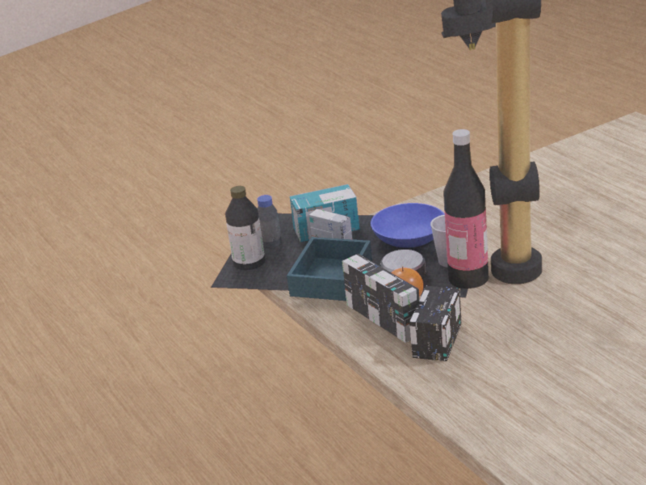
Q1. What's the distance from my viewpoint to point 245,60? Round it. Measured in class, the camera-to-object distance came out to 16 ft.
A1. 16 ft

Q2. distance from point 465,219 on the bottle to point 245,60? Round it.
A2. 10 ft

